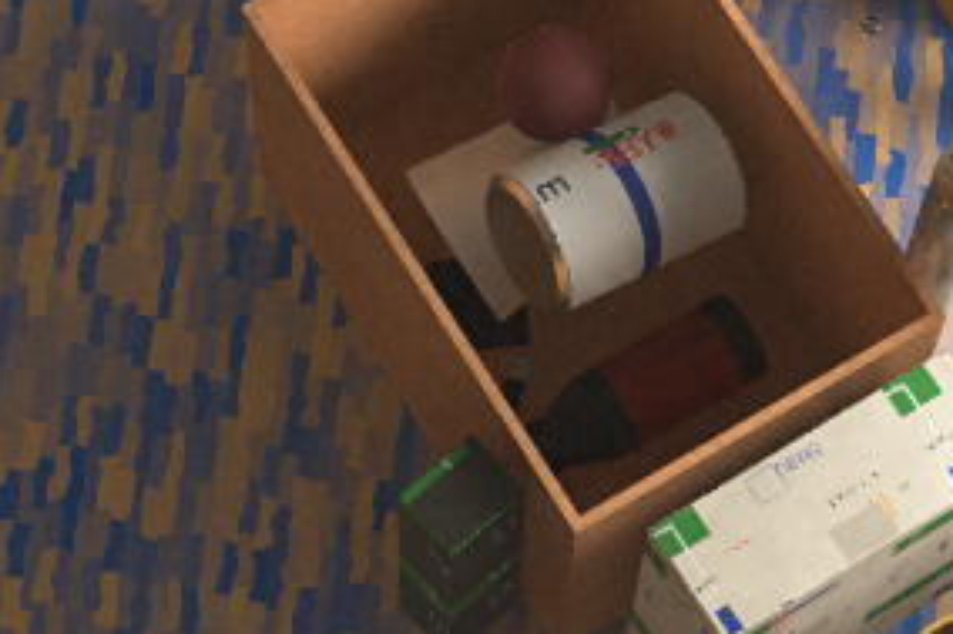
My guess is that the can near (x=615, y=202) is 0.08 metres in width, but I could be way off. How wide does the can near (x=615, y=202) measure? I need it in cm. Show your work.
Depth ≈ 185.7 cm
Opposite edges: (585, 135), (650, 268)
Apparent span = √((650 - 585)² + (268 - 135)²) = 148 px
Focal length ≈ 3870 px
Actual span = depth · apparent span / focal length = 185.7 · 148 / 3870 = 7.1 cm
